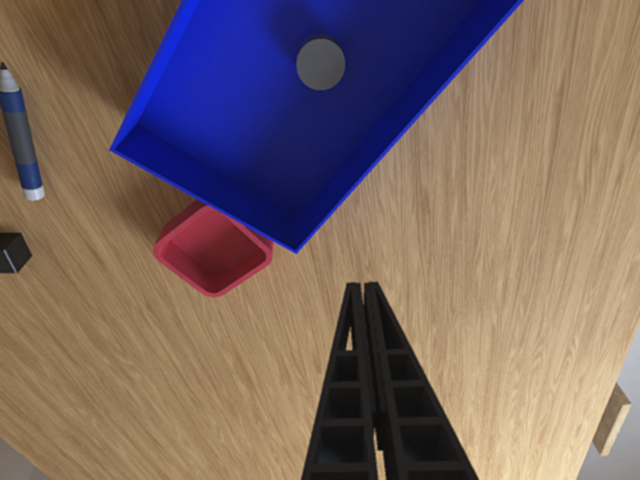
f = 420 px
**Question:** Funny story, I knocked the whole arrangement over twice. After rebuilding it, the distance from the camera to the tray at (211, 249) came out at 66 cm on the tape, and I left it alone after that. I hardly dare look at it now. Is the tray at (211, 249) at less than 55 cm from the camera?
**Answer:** No.

